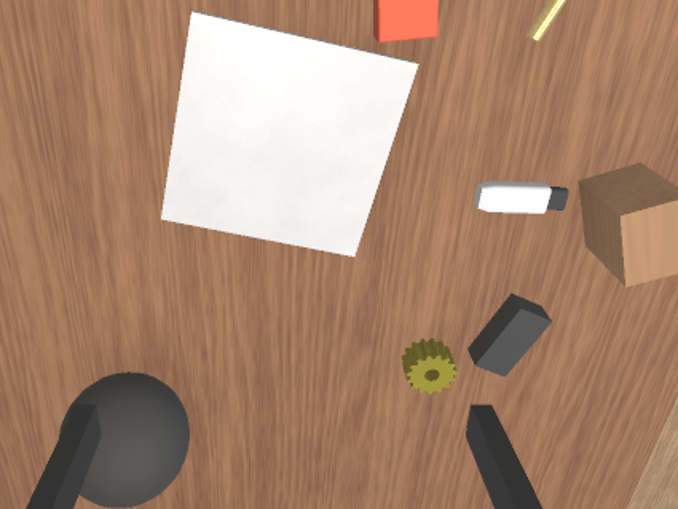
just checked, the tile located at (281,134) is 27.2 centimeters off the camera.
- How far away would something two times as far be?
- 54.4 centimeters.
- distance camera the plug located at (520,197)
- 29.9 centimeters.
